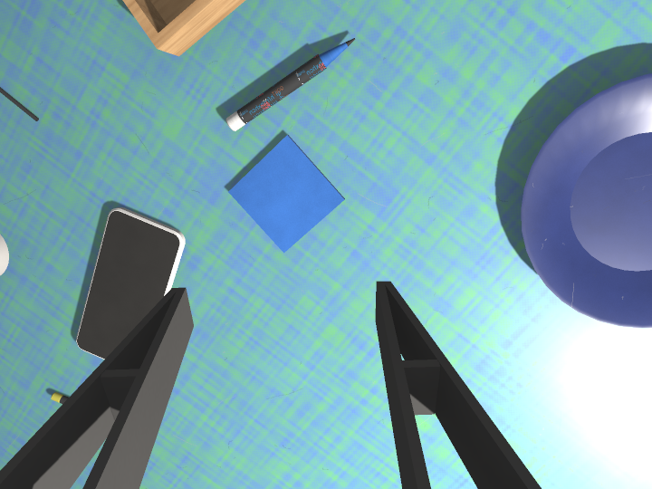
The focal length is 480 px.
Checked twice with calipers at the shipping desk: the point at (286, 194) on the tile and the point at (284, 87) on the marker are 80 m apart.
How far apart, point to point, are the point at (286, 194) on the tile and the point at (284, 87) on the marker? Roughly 80 mm. The 80 m figure must have the wrong number or unit.
